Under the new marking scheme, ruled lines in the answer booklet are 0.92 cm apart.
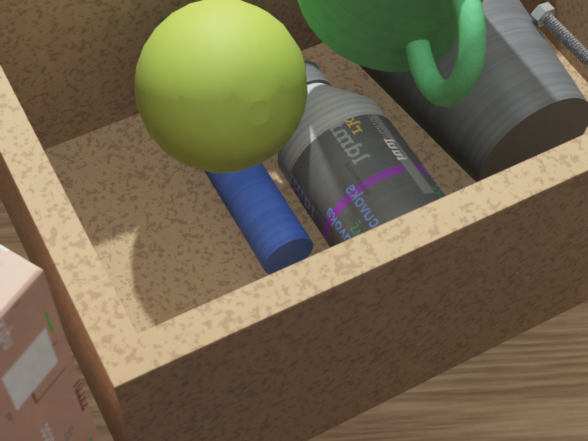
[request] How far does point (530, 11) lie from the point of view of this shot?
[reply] around 56.5 cm
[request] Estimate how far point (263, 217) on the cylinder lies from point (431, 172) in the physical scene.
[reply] around 9.3 cm
